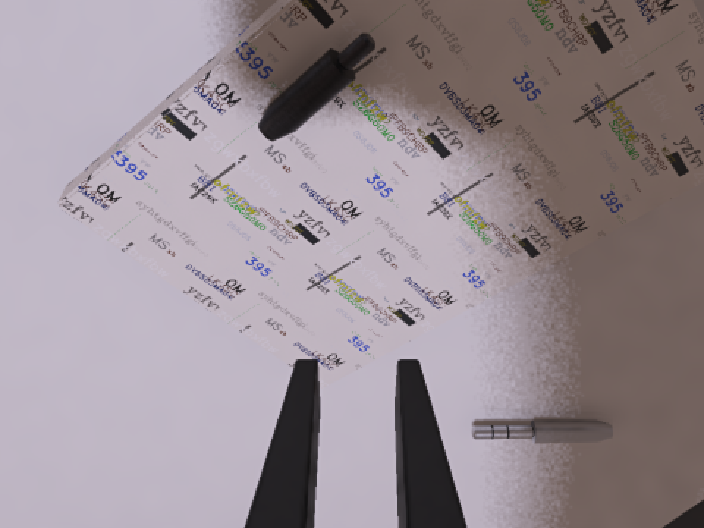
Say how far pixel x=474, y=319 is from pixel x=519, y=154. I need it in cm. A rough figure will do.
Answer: Roughly 9 cm in a straight line.
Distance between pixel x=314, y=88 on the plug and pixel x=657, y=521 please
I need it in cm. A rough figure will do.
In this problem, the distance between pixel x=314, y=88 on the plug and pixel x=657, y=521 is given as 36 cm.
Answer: I get 36 cm.
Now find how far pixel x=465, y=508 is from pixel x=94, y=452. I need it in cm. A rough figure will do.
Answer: Straight line: 21 cm.
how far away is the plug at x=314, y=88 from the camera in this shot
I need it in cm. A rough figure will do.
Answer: 20 cm.
